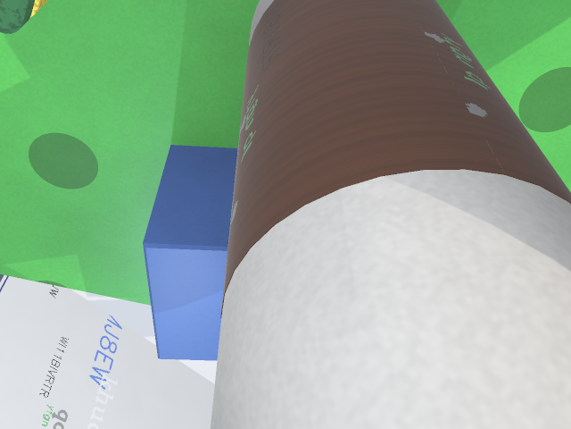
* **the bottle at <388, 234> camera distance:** 4.3 cm
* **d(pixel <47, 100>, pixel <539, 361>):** 13.2 cm
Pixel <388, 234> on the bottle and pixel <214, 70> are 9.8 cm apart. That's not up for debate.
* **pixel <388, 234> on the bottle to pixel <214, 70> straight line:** 9.8 cm
